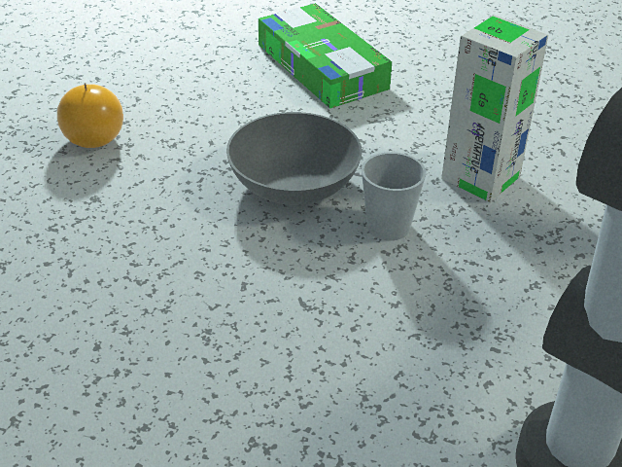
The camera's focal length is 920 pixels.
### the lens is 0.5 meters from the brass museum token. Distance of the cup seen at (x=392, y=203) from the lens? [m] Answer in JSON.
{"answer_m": 1.012}

